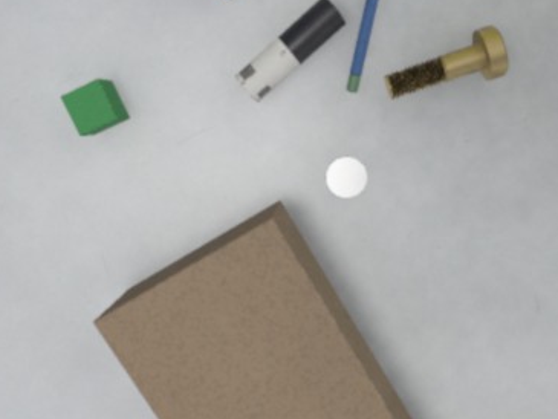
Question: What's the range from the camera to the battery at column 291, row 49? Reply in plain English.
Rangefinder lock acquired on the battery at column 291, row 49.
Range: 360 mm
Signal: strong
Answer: 360 mm, as you mentioned.

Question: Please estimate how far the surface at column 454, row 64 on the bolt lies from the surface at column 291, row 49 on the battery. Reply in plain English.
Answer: 96 mm

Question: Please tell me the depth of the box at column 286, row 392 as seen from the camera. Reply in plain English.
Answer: Depth: 344 mm.

